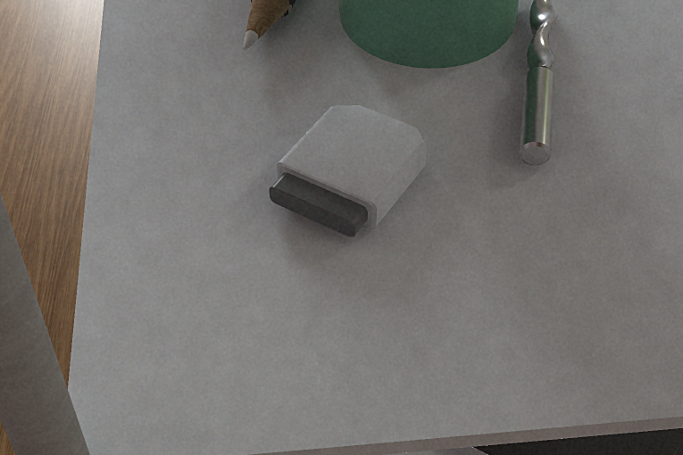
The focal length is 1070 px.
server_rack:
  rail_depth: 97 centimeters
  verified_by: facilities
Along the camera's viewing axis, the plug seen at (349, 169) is 30 centimeters out.
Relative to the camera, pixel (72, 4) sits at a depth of 79 centimeters.
